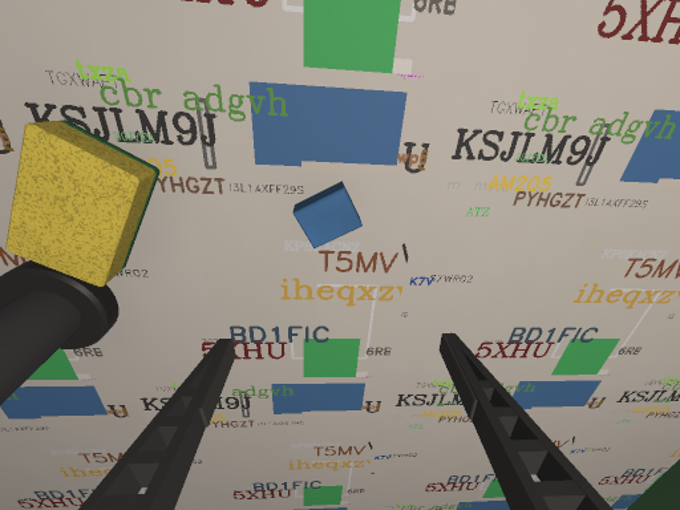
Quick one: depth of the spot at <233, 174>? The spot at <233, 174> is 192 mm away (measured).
The range from the camera to the spot at <233, 174> is 192 mm.
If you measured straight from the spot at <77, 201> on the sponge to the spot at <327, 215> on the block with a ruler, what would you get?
As the crow flies, the spot at <77, 201> on the sponge to the spot at <327, 215> on the block is 142 mm.
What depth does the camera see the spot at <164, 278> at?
Relative to the camera, the spot at <164, 278> sits at a depth of 225 mm.
